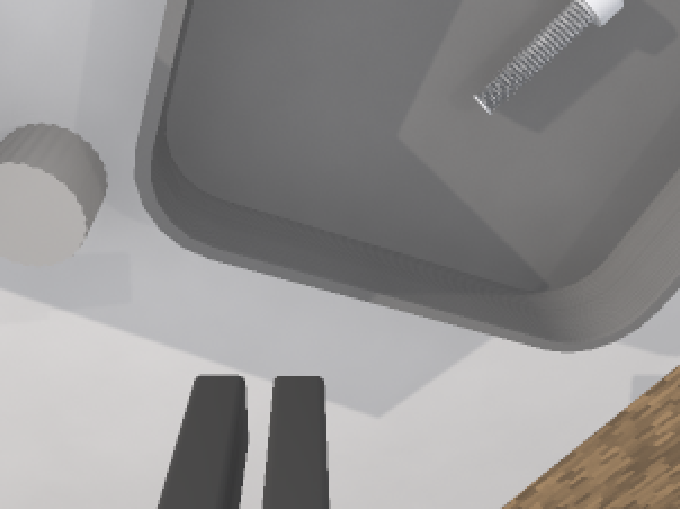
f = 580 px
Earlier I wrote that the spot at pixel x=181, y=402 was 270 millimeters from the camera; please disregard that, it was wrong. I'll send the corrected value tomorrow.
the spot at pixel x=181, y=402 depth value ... 233 millimeters
